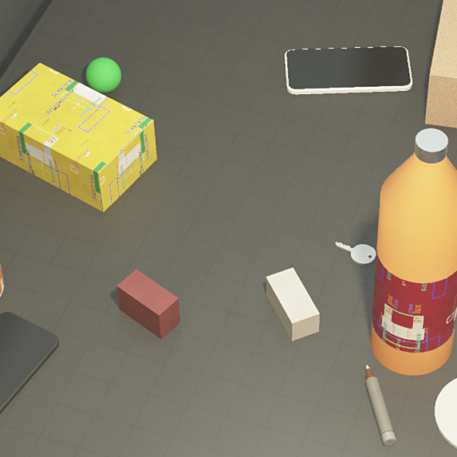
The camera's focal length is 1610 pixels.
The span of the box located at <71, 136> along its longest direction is 0.6 ft.
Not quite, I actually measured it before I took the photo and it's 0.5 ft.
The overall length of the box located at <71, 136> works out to 0.5 ft.
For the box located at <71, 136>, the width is 0.3 ft.
